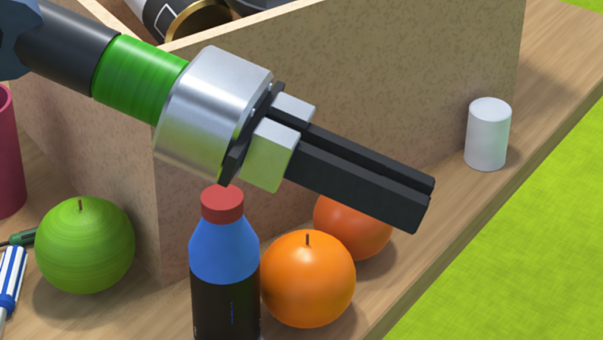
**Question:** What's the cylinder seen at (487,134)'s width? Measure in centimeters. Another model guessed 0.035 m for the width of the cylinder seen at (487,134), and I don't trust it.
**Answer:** 4

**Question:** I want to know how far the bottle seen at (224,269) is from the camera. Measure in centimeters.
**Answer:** 75.4

